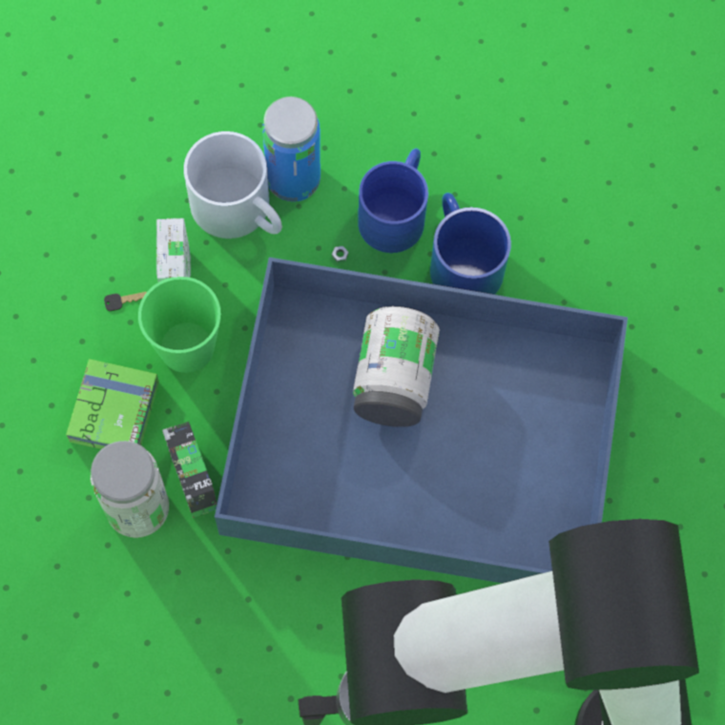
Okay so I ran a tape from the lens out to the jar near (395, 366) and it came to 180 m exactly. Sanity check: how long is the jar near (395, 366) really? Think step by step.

180 m can't be right, so I'll go by the picture.
Distance ≈ 183.5 cm
Opposite edges: (384, 424), (406, 308)
Span in pixels = √((406 − 384)² + (424 − 308)²) = 118 px
Focal length ≈ 1690 px
Real span = distance × span in pixels / focal length = 183.5 × 118 / 1690 = 12.8 cm
